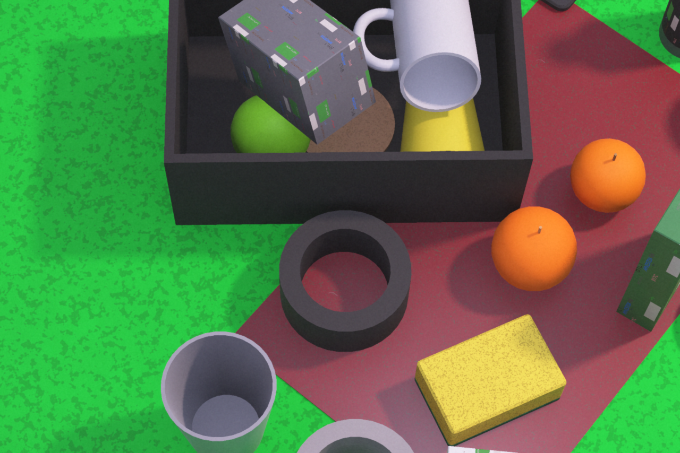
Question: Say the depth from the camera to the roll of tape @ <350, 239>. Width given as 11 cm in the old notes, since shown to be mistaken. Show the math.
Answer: Real span ≈ 10.9 cm
Edges: (279, 281), (410, 281)
Span in the image = 410 − 279 = 131 px
Focal length ≈ 1590 px
Distance = focal length × real span ÷ span in the image = 1590 × 10.9 ÷ 131 = 132.3 cm
